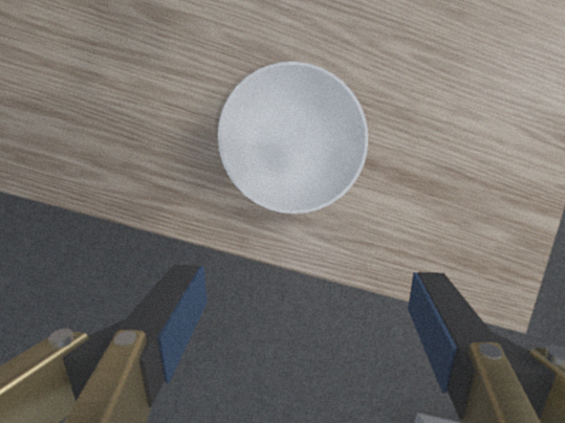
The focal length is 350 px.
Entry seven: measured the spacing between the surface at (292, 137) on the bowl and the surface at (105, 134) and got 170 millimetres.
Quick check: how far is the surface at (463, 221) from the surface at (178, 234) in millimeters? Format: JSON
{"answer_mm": 280}
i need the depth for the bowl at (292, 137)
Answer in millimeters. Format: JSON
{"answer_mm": 331}
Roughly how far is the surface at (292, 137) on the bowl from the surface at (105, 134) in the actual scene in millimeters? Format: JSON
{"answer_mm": 170}
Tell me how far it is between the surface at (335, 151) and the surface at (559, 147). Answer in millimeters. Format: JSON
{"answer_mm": 234}
